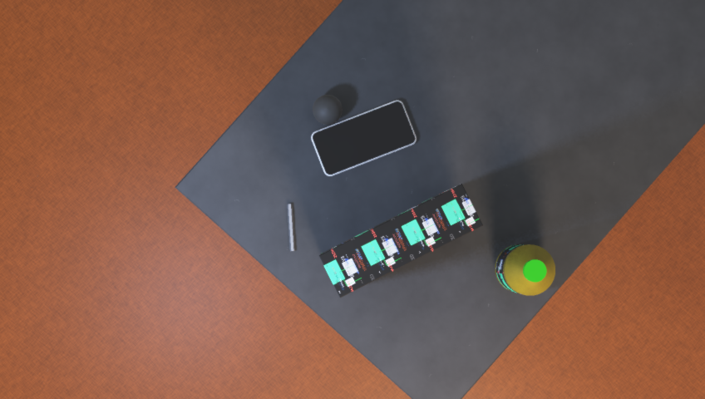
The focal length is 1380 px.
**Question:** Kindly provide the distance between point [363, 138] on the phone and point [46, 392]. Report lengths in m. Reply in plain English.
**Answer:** My estimate is 1.23 m.

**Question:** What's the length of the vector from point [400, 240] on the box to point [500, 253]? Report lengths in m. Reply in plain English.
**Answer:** Estimated: 0.31 m.

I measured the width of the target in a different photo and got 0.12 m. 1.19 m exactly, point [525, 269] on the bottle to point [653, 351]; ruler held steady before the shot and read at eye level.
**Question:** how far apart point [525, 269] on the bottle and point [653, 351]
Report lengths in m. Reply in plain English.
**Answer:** 1.19 m

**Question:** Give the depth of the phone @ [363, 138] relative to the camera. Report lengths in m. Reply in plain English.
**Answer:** That's 2 m.

